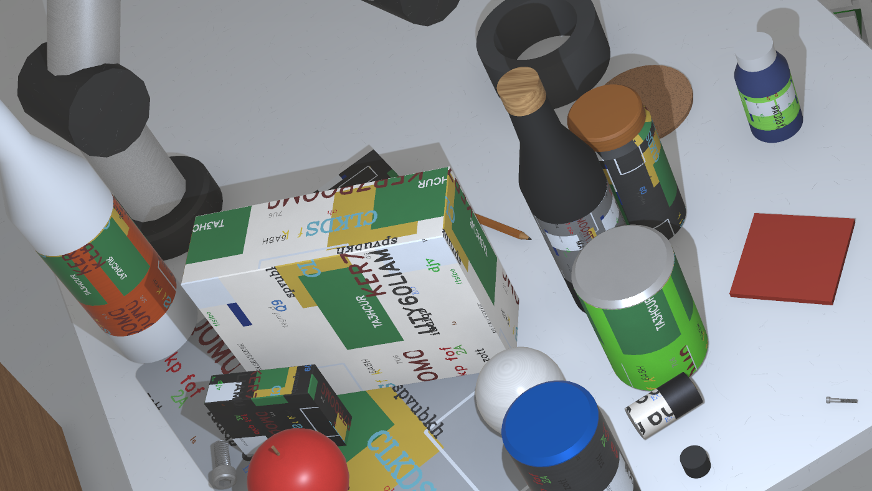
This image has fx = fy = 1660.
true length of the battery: 52 millimeters
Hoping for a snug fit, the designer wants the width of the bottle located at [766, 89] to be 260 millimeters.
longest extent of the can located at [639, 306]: 119 millimeters
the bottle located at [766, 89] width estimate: 41 millimeters
